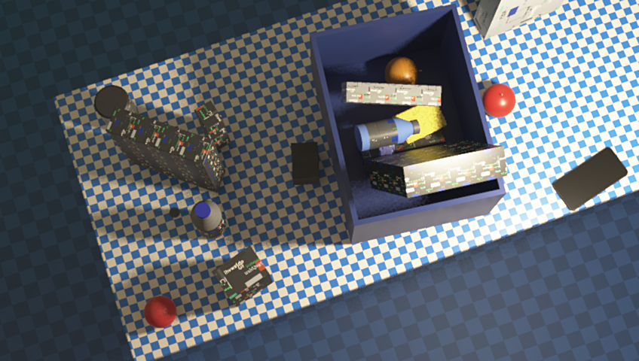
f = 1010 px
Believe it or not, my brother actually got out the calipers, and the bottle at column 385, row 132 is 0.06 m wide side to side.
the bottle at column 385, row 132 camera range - 2.35 m
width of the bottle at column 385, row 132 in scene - 0.06 m
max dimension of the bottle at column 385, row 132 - 0.15 m
